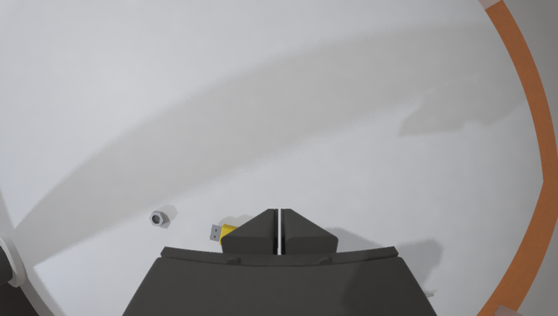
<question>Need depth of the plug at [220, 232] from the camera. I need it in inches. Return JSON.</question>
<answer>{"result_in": 7}</answer>
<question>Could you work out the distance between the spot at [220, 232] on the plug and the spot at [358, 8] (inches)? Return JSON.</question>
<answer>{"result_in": 11.4}</answer>
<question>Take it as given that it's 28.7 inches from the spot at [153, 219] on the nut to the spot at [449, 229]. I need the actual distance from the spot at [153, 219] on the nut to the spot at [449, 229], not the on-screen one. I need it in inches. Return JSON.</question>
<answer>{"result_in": 28.7}</answer>
